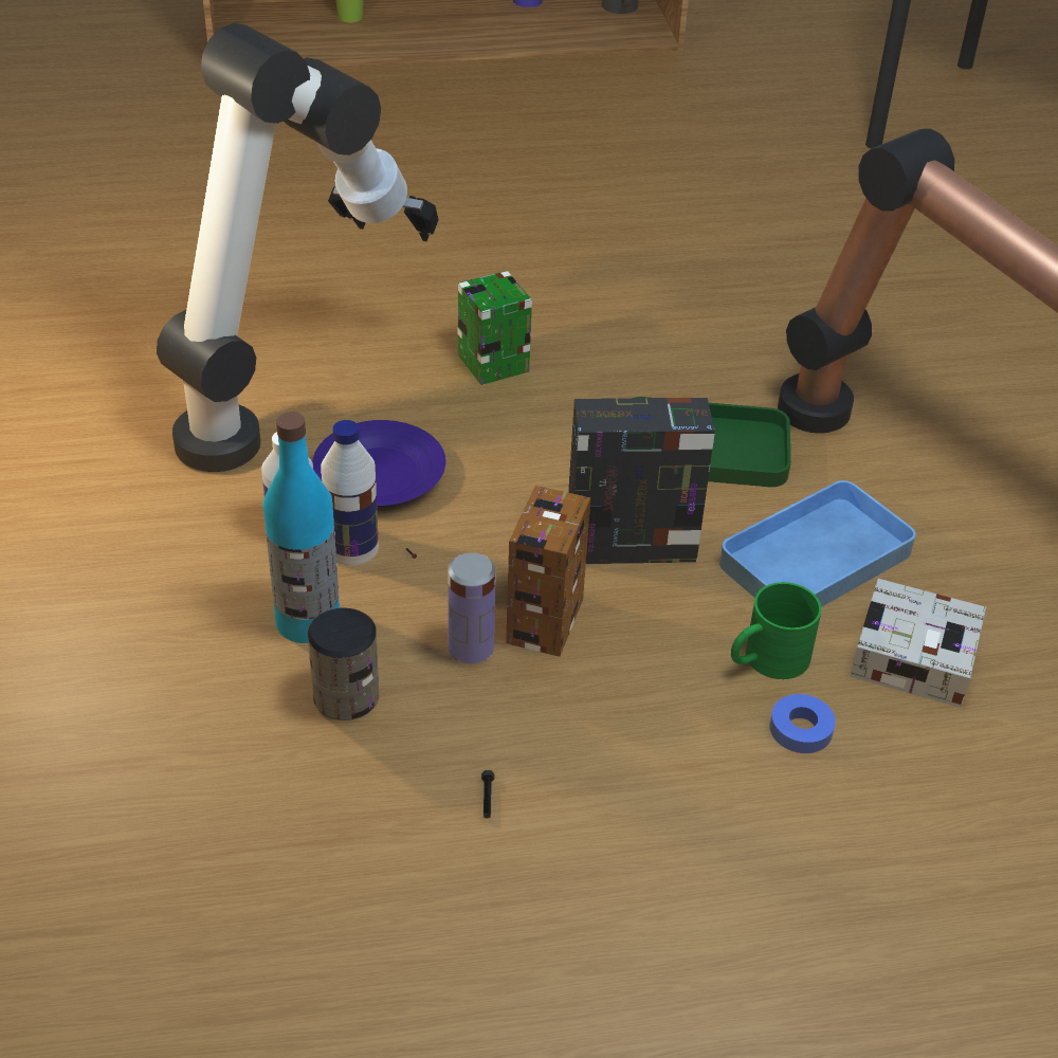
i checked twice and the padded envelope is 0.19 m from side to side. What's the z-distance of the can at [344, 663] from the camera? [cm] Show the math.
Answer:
Physical span: about 7.2 cm
Edge pixels: (310, 665), (377, 662)
Span in the image = sqrt((377 - 310)^2 + (665 - 662)^2) = 67 px
Focal length: about 1610 px
Distance from the camera = focal length * physical span / span in the image = 1610 * 7.2 / 67 = 173.0 cm
